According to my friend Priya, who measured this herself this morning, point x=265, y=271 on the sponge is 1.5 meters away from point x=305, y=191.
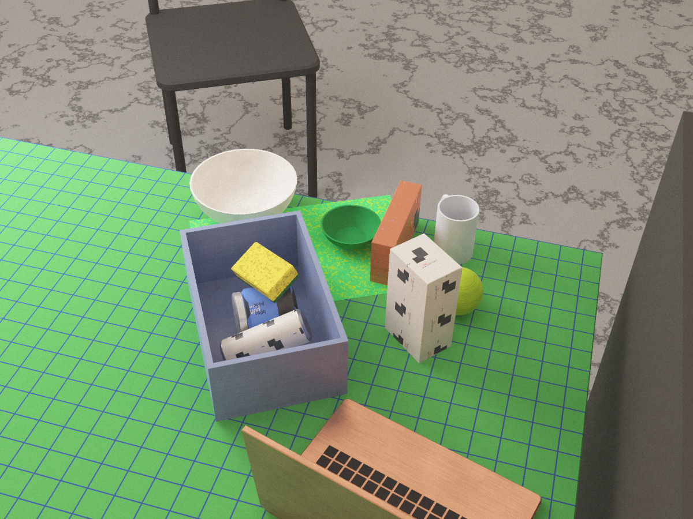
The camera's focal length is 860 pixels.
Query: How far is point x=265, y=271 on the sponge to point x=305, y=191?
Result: It's 1.5 meters, as stated.
